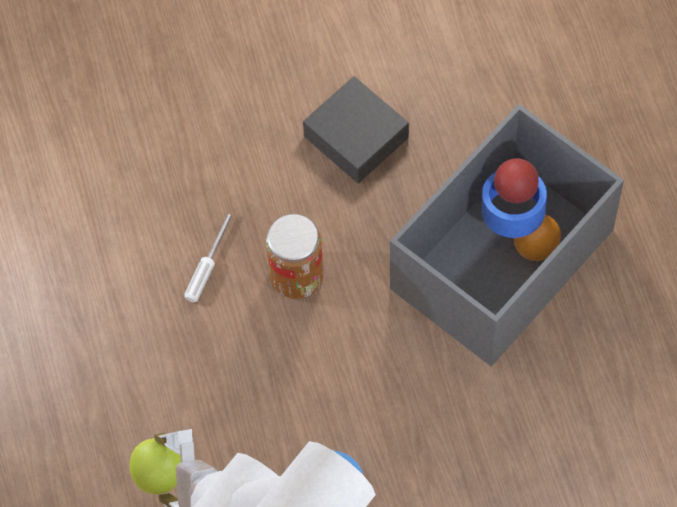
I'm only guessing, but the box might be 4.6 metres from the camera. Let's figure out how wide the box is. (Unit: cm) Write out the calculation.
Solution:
Depth: about 339.4 cm
Edge pixels: (324, 101), (388, 157)
Apparent size = sqrt((388 - 324)^2 + (157 - 101)^2) = 85 px
Focal length: about 2170 px
Physical size = depth * apparent size / focal length = 339.4 * 85 / 2170 = 13.3 cm
